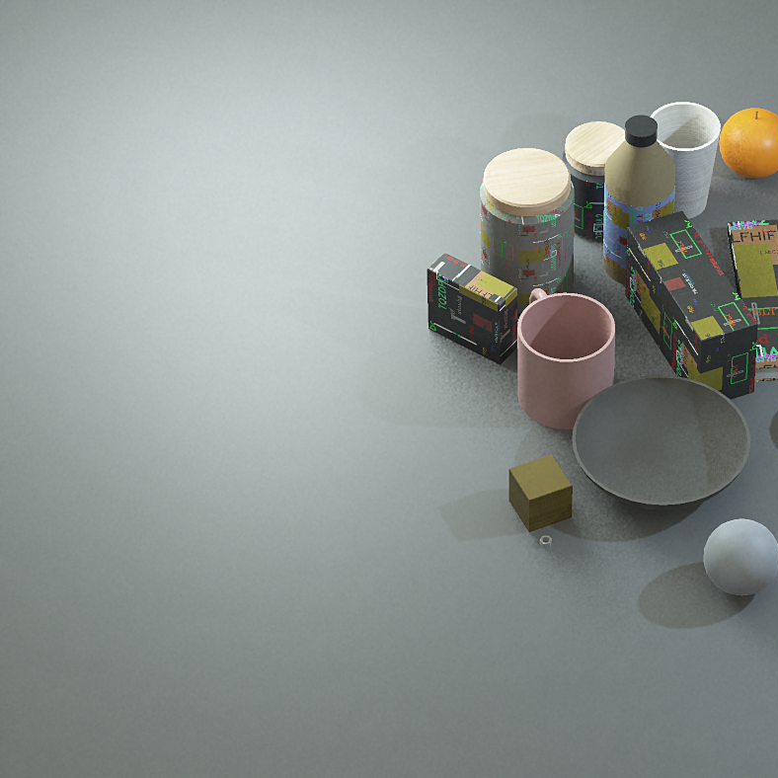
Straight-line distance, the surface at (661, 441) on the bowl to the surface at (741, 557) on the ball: 0.21 m.
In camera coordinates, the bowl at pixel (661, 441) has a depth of 3.57 m.
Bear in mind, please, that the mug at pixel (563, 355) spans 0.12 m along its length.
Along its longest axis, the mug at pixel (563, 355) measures 0.12 m.
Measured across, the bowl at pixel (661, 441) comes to 0.15 m.
